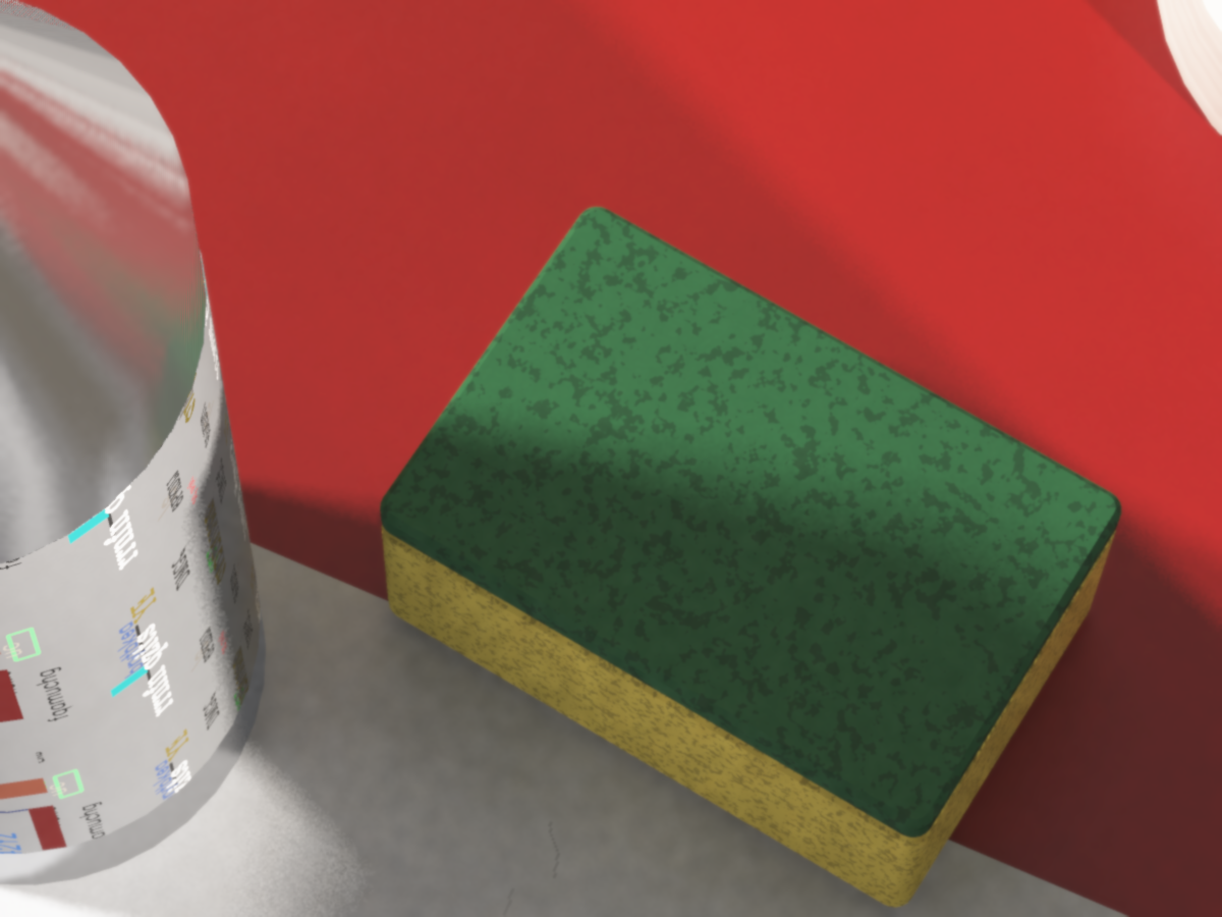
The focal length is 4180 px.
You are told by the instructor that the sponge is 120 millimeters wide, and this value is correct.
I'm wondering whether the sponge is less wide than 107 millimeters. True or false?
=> false
